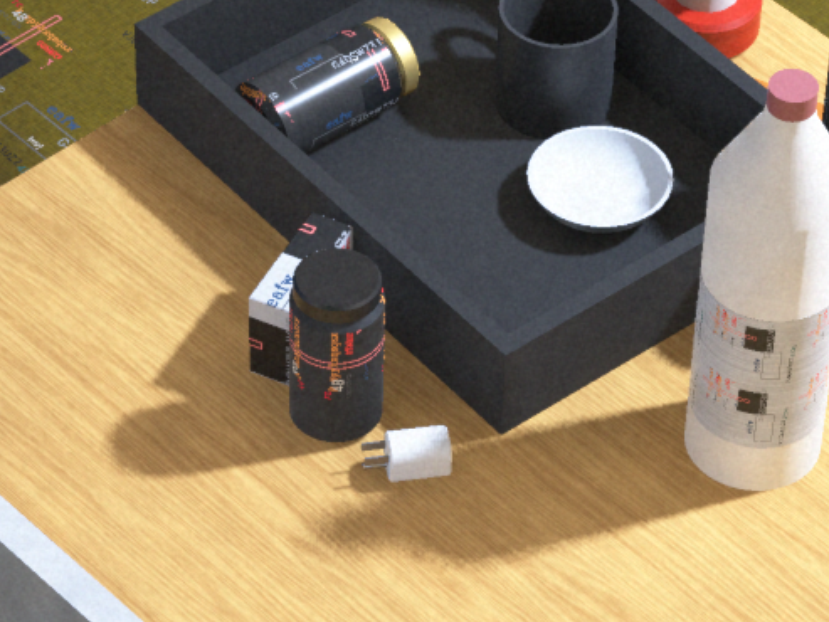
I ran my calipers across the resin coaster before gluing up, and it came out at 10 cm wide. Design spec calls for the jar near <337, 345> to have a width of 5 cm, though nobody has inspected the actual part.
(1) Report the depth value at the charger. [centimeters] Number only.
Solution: 263
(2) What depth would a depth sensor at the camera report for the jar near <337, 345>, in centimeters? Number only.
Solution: 260
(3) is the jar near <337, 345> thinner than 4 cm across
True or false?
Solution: False.
